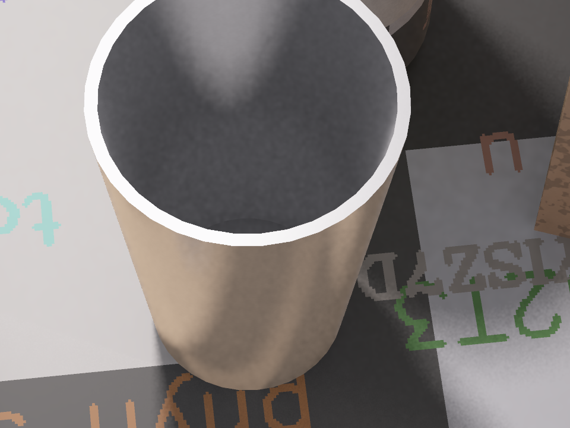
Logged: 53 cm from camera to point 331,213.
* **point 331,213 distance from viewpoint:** 53 cm
